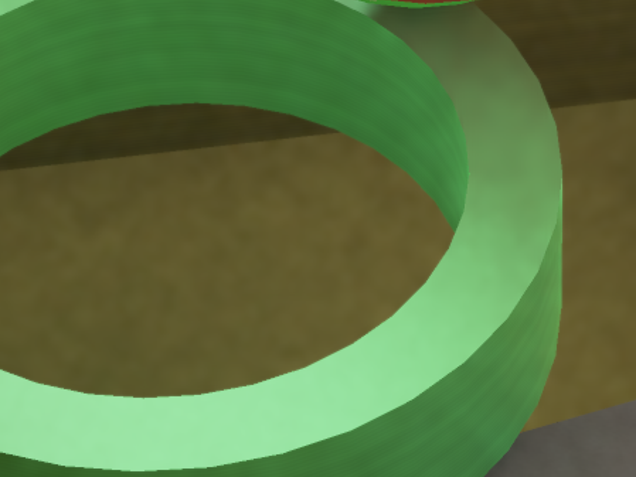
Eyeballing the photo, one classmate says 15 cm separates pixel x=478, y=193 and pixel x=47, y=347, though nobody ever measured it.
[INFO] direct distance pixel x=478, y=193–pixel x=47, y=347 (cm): 10.2
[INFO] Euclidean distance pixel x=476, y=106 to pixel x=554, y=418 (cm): 8.3
